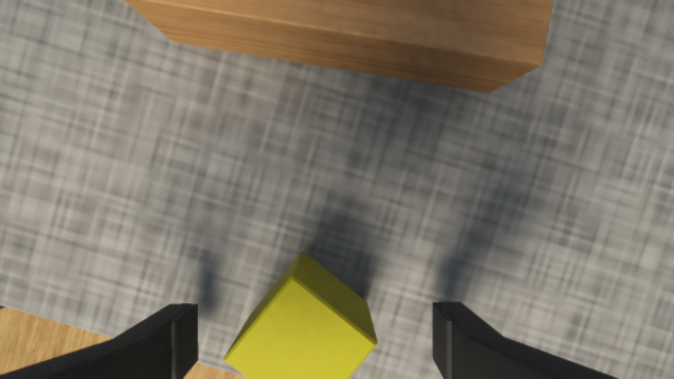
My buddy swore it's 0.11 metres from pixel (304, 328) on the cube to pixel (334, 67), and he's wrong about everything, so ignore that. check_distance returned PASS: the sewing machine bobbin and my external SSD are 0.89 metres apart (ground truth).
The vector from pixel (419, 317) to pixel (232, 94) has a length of 0.12 metres.
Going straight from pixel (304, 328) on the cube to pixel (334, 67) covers 0.1 metres.
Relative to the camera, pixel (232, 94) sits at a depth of 0.14 metres.
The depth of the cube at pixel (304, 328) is 0.11 metres.
